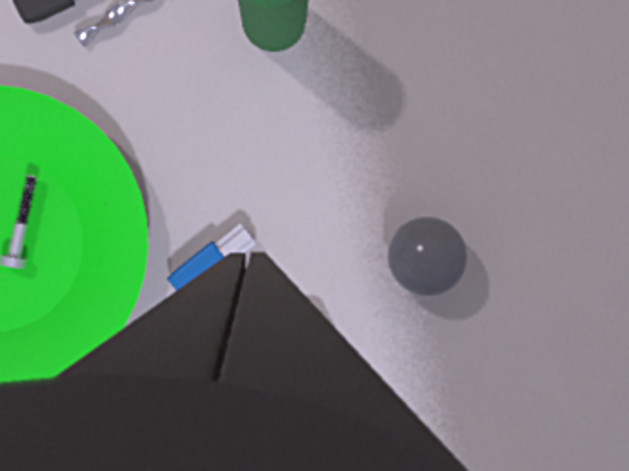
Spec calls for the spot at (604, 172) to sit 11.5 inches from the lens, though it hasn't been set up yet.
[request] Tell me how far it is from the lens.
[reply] 15.7 inches
